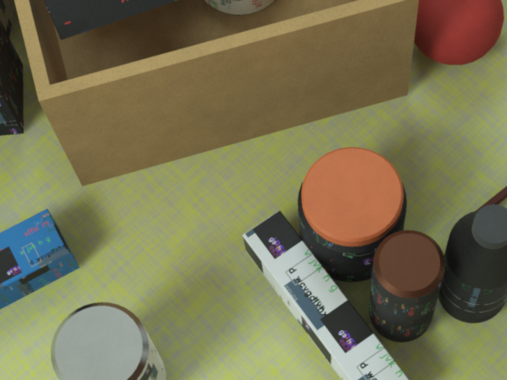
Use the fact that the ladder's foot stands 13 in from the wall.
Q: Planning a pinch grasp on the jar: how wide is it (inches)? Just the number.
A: 3.1
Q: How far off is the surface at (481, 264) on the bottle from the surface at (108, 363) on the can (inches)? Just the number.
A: 11.3
